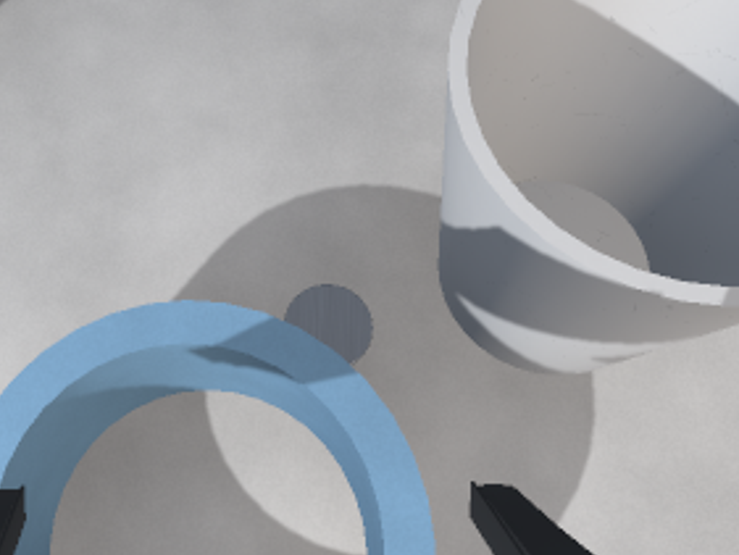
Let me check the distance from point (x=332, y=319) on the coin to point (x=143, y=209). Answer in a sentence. It comes to 6 cm.
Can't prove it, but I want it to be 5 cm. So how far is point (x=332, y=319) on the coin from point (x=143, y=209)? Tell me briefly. ~6 cm
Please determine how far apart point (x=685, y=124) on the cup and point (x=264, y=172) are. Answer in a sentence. The distance is about 10.3 cm.
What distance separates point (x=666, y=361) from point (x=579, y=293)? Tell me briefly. Just about 9.5 cm.
